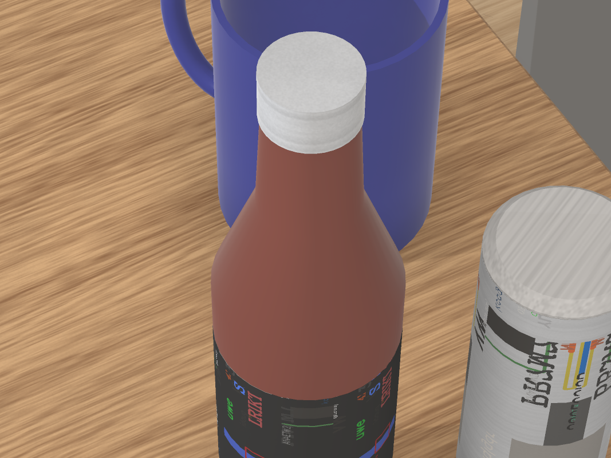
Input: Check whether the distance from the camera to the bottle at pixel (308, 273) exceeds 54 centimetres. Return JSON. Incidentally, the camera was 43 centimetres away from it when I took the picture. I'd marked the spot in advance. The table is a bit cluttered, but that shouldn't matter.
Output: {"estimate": false}
